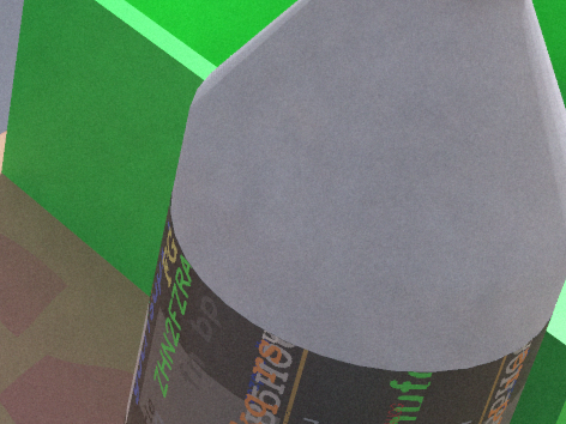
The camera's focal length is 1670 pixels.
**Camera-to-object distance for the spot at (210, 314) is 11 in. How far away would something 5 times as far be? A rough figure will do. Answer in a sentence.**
Going by the figure you gave, it's 55 in.

